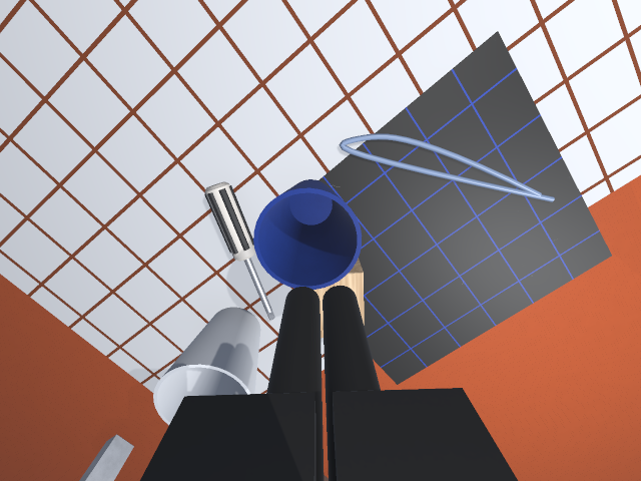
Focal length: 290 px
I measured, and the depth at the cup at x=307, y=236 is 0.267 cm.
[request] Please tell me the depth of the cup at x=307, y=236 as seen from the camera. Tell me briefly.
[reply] That 0.267 cm doesn't fit this picture. I'd estimate 0.267 metres.
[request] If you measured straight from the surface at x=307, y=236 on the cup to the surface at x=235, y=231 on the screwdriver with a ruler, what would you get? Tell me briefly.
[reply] Approximately 0.071 metres.
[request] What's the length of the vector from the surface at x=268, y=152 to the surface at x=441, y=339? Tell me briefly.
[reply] 0.293 metres or so.
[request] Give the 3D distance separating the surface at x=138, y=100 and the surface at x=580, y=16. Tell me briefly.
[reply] Around 0.388 metres.
